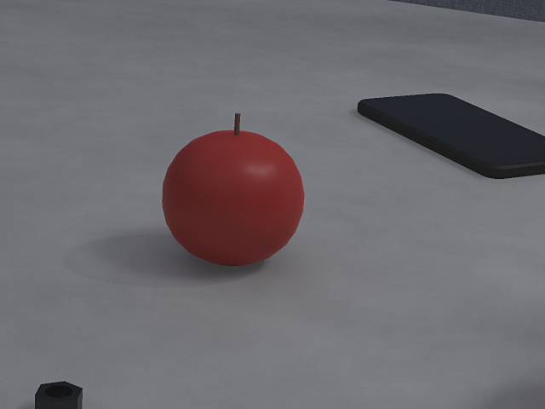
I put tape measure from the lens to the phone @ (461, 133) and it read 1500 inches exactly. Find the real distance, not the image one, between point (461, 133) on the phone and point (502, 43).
12.5 inches.
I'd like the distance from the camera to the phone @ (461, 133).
1500 inches can't be right. It looks like about 37 inches.
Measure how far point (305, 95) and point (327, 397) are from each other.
18.4 inches.
